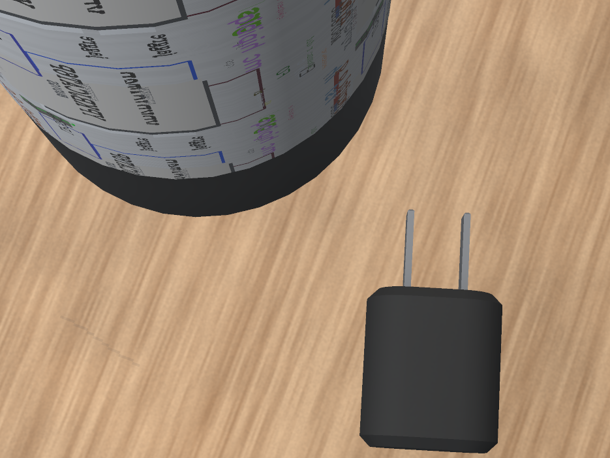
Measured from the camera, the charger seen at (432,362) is 27 centimetres away.
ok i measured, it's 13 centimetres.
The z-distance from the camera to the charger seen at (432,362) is 13 centimetres.
